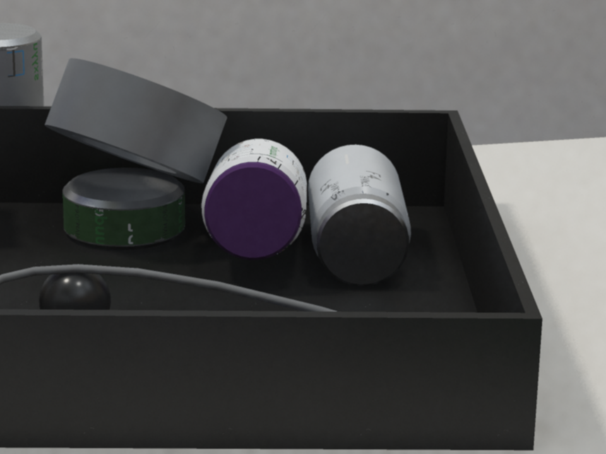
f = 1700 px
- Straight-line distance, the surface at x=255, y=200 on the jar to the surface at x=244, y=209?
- 0.4 inches
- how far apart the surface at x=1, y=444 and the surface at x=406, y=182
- 18.2 inches
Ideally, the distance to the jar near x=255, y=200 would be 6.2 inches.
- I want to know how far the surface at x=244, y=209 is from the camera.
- 42.2 inches
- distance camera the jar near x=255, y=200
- 42.2 inches
